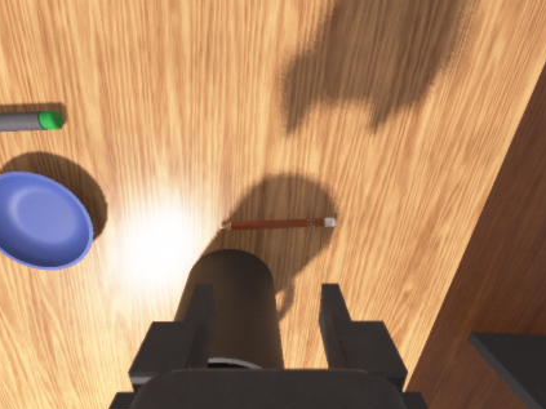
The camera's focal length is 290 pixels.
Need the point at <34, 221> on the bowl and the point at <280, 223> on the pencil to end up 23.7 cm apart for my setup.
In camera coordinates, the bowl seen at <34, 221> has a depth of 22.1 cm.
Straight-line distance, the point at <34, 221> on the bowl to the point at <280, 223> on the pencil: 19.6 cm.
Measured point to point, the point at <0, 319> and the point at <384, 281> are 36.2 cm apart.
